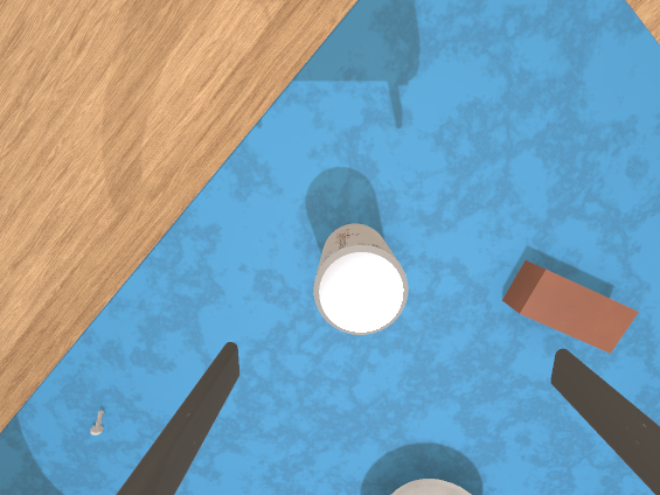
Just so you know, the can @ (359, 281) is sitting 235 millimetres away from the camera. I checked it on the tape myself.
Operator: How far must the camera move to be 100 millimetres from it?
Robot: 135 millimetres
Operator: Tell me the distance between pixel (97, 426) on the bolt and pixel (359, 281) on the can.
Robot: 373 millimetres
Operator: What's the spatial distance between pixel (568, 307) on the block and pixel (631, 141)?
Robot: 171 millimetres
